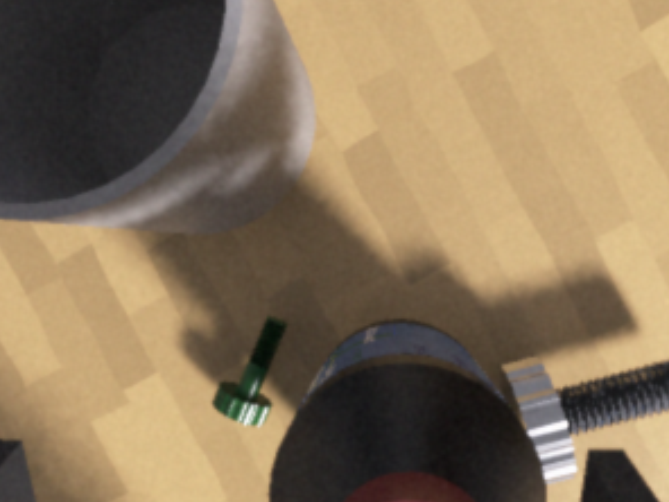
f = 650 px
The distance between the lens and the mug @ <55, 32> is 19.7 centimetres.
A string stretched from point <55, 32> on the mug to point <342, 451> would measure 15.1 centimetres.
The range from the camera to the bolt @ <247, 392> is 21.4 centimetres.
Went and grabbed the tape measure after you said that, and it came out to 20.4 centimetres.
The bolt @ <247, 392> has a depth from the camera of 20.4 centimetres.
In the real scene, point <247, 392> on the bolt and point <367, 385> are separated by 8.6 centimetres, point to point.
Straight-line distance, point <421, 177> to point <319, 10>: 6.3 centimetres.
